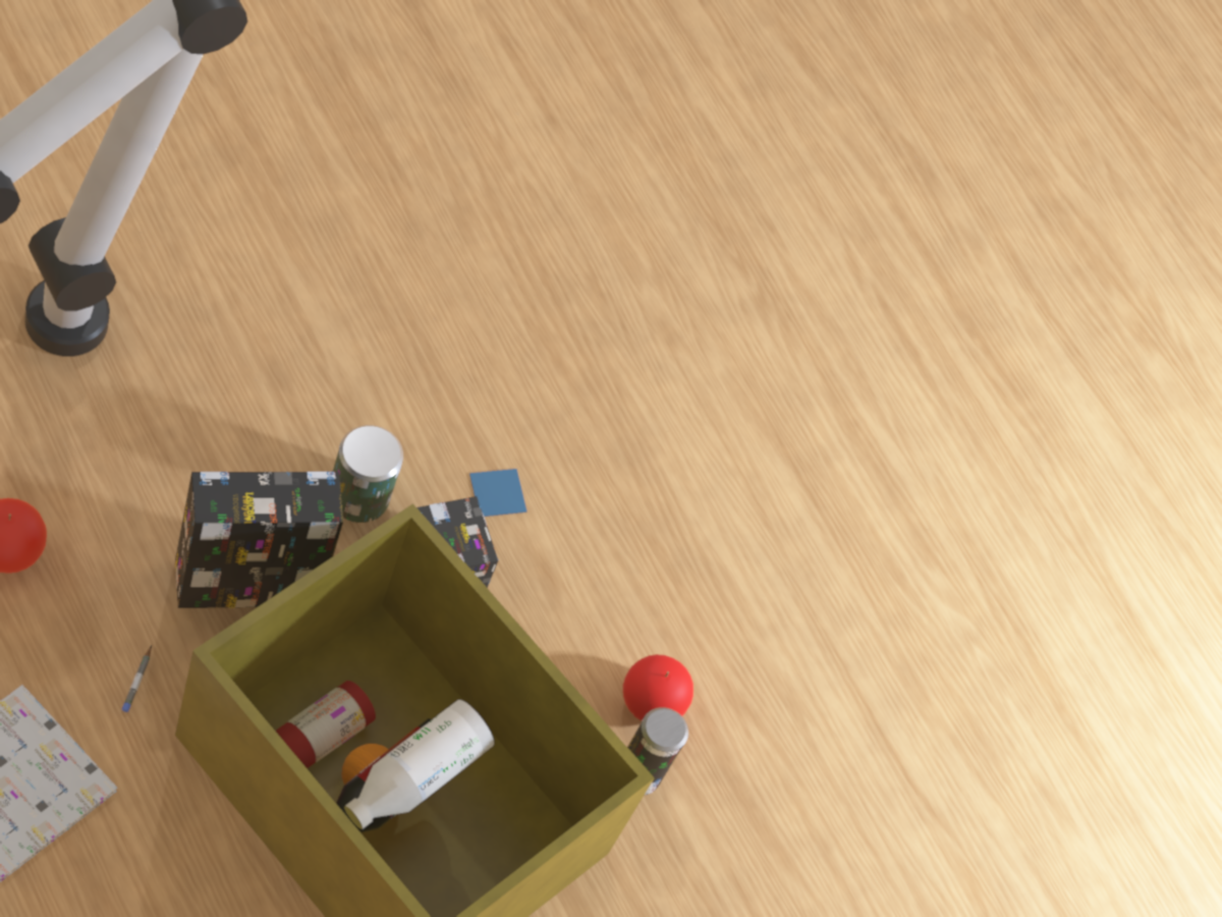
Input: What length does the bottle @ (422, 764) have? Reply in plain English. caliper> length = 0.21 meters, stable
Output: 0.21 meters end to end.
